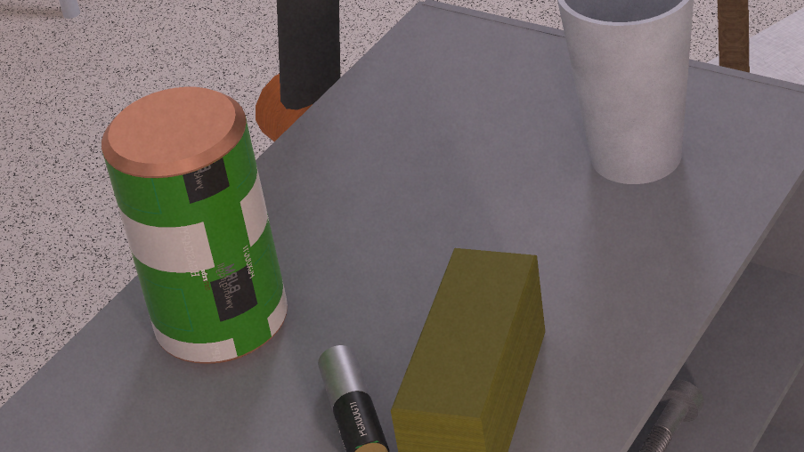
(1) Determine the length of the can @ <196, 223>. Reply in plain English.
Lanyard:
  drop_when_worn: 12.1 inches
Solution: The span of the can @ <196, 223> along its longest direction is 5.2 inches.
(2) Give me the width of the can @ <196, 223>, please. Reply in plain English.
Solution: For the can @ <196, 223>, the width is 2.5 inches.
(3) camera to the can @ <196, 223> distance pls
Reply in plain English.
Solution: The distance between the lens and the can @ <196, 223> is 30.5 inches.
